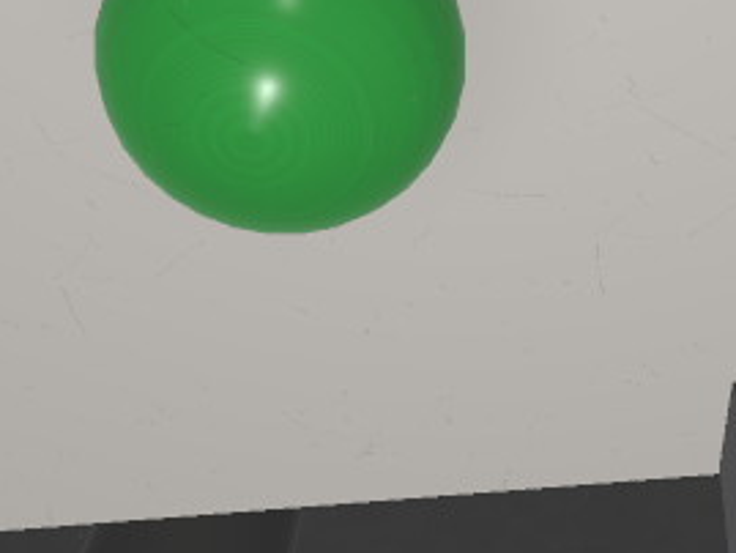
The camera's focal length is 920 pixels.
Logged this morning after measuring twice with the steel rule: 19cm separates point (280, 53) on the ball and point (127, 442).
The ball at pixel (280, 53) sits 15cm from the camera.
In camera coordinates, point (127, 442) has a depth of 31cm.
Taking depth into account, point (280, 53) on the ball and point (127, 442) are 19cm apart.
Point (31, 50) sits 23cm from the camera.
